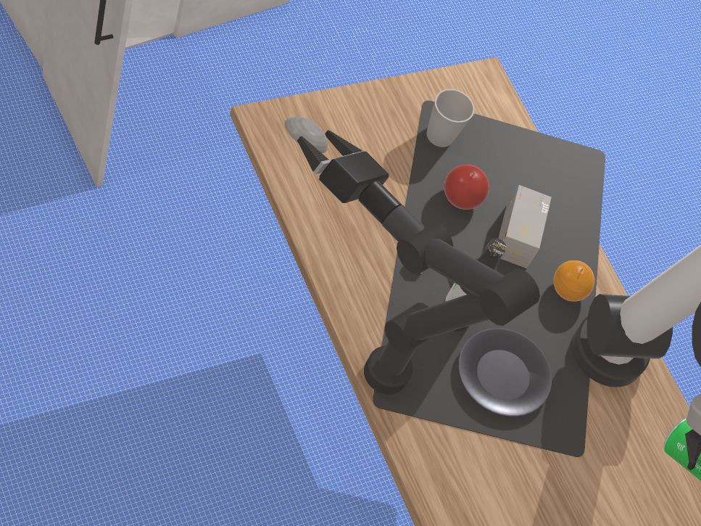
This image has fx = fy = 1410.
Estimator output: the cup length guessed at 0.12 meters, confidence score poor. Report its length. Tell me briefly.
0.11 meters.
